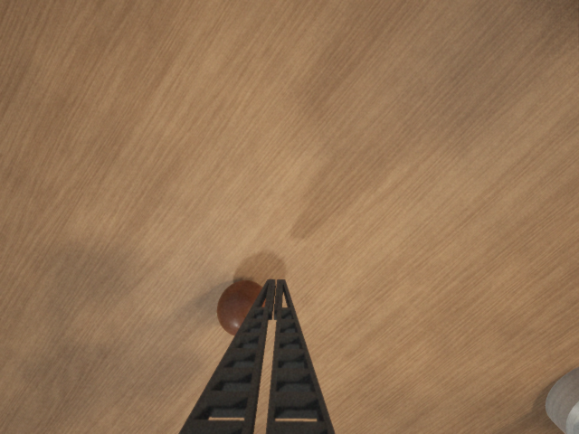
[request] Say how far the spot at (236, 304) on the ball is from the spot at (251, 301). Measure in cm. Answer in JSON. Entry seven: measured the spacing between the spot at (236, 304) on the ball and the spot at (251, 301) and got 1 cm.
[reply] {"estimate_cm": 1}
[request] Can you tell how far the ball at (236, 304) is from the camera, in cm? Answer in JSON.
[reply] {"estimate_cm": 14.6}
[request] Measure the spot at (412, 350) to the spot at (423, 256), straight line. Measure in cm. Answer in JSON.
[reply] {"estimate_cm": 9}
